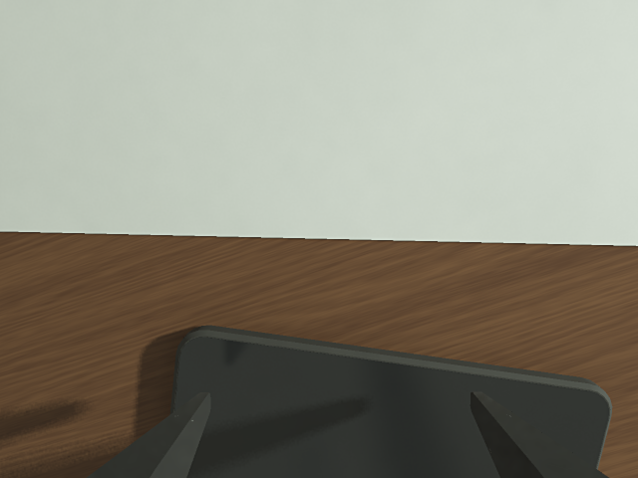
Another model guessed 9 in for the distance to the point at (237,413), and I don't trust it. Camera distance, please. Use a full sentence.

The camera is separated from the point at (237,413) by 6.9 in.

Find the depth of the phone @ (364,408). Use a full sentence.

The camera is separated from the phone @ (364,408) by 6.9 in.

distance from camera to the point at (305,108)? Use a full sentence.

The depth of the point at (305,108) is 6.5 in.

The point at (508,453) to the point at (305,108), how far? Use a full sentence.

The segment joining the point at (508,453) and the point at (305,108) has a length of 4.6 in.

